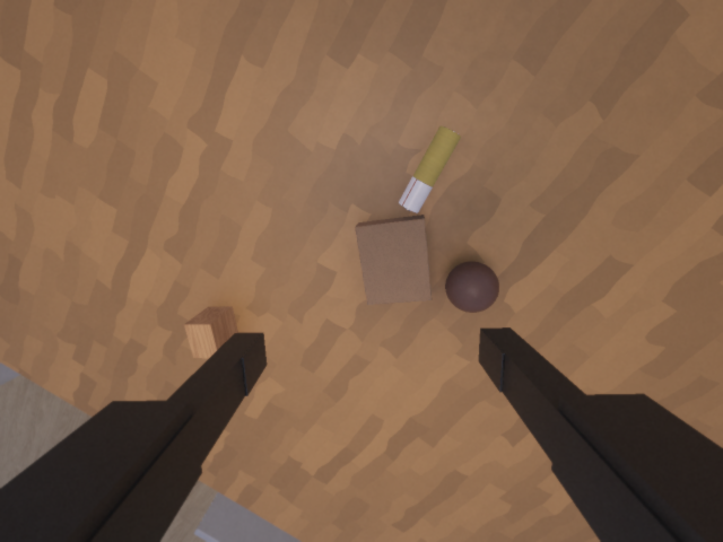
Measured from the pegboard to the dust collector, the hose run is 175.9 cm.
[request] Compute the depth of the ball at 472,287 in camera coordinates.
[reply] 24.5 cm
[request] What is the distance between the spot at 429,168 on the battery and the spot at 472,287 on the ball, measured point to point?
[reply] 9.7 cm
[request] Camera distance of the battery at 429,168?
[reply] 24.3 cm
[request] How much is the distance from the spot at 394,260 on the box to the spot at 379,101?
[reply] 12.7 cm
